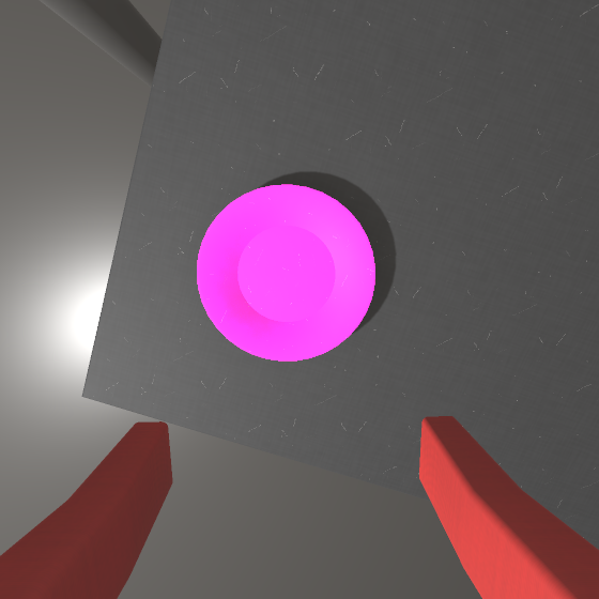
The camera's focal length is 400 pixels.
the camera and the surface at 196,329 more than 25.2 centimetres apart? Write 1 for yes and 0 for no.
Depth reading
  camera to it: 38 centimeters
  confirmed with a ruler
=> 1.
